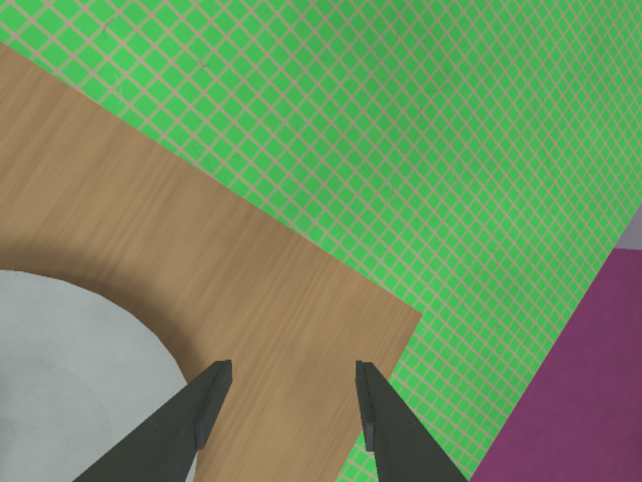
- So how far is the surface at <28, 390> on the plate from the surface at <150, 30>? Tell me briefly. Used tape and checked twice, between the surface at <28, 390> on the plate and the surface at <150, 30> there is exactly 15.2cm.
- The distance from the surface at <28, 390> on the plate to the surface at <150, 30> is 15.2cm.
